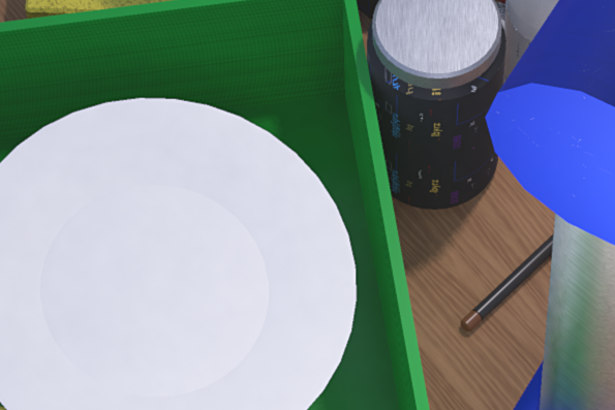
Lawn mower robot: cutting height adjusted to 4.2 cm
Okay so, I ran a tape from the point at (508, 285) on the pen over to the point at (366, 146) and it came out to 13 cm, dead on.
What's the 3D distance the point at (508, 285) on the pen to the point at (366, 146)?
13 cm.
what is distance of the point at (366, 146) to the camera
154.8 cm.
